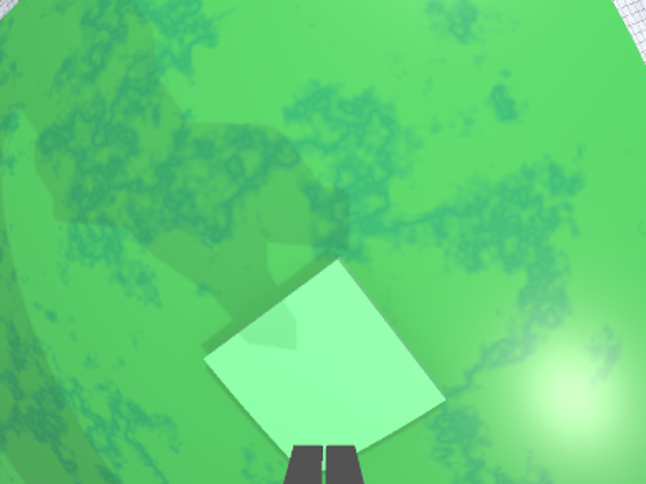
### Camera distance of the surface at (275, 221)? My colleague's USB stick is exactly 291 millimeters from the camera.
approx. 180 millimeters

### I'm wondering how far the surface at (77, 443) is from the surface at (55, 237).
approx. 125 millimeters

